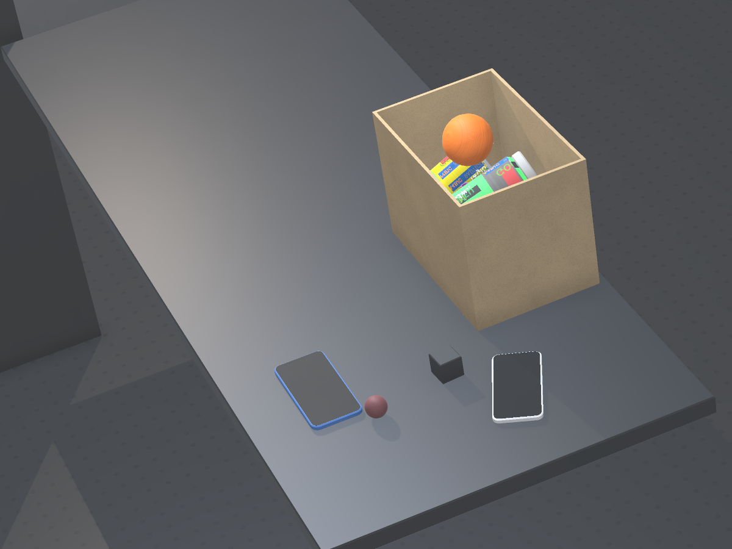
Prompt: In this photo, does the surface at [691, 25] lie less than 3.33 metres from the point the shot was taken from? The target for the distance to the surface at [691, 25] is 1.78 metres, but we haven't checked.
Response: No.

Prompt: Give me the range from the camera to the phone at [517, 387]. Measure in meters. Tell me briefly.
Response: Seen from the camera, the phone at [517, 387] lies at a depth of 3.42 metres.

